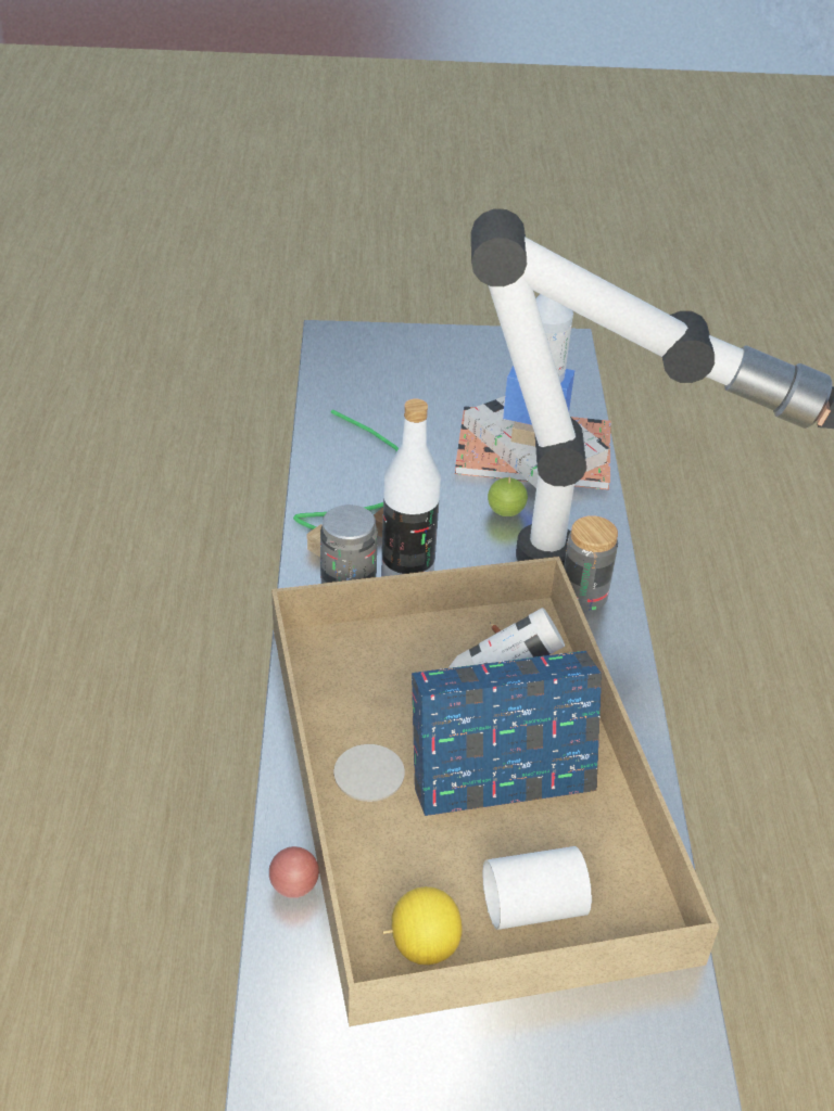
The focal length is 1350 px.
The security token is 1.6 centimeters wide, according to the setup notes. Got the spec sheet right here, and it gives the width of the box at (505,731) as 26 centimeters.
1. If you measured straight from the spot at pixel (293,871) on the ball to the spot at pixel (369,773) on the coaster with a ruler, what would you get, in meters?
about 0.24 meters
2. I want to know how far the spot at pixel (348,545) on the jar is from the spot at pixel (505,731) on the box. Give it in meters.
about 0.45 meters
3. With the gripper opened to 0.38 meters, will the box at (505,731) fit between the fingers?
yes
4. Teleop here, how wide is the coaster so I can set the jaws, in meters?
about 0.1 meters
